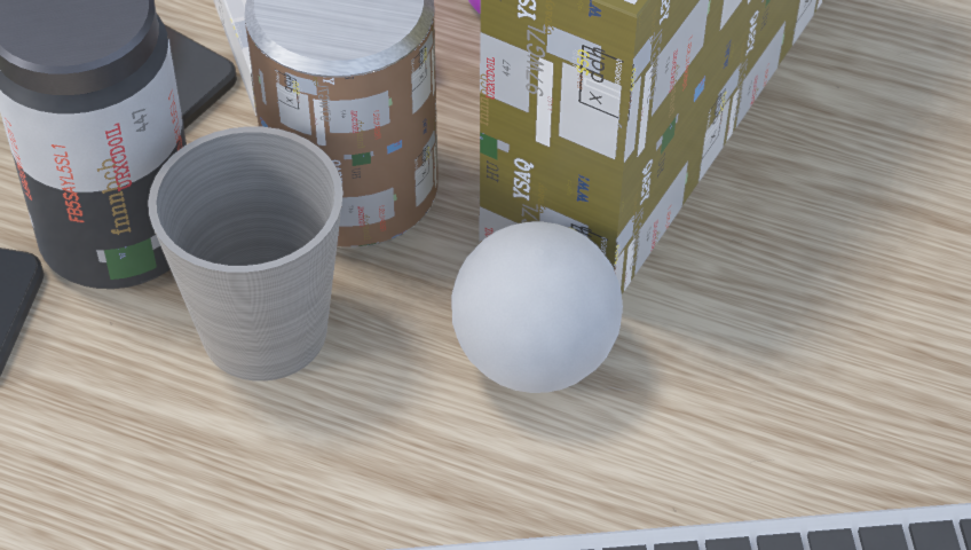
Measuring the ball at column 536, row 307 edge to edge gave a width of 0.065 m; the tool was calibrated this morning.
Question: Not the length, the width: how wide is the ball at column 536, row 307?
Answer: 0.065 m

